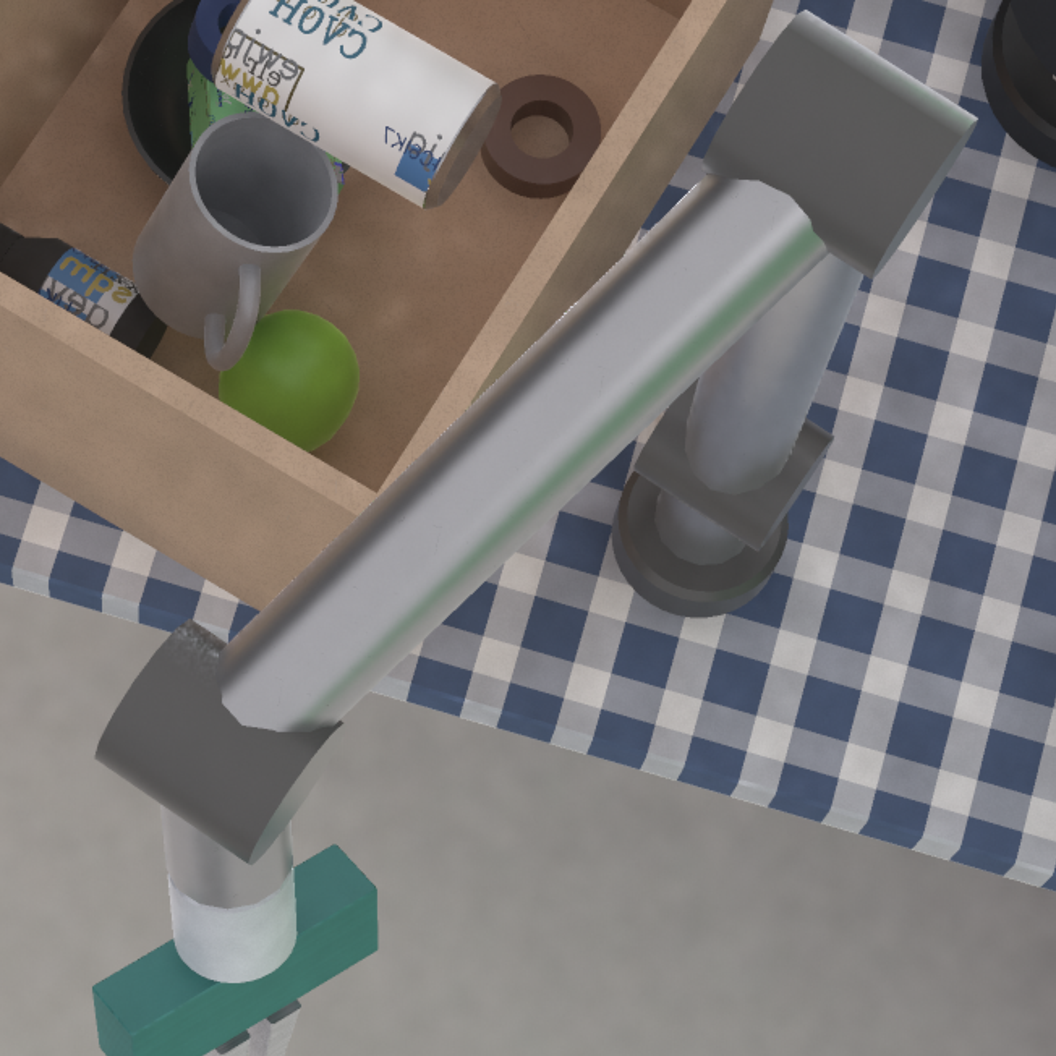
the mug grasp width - 0.07 meters.
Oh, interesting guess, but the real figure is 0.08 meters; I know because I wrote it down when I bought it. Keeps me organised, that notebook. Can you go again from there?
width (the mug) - 0.08 meters.
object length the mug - 0.12 meters.
